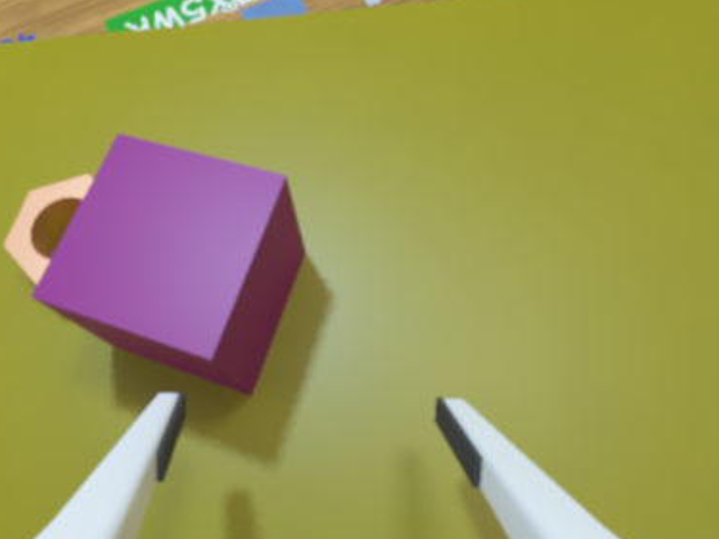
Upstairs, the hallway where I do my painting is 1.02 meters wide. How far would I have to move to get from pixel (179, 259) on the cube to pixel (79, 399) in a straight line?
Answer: A straight line from pixel (179, 259) on the cube to pixel (79, 399) would be 0.079 meters long.
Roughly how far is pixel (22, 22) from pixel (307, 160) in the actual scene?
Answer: The segment joining pixel (22, 22) and pixel (307, 160) has a length of 0.162 meters.
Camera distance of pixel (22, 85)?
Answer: Pixel (22, 85) sits 0.241 meters from the camera.
